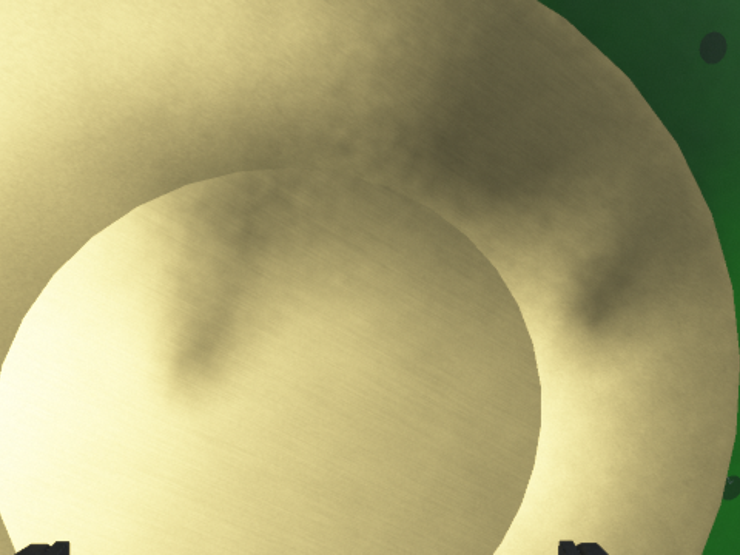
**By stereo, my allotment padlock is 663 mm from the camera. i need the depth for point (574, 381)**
around 181 mm

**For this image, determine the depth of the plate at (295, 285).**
around 164 mm

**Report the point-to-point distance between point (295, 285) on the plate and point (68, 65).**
around 63 mm

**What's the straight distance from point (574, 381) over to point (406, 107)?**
around 79 mm

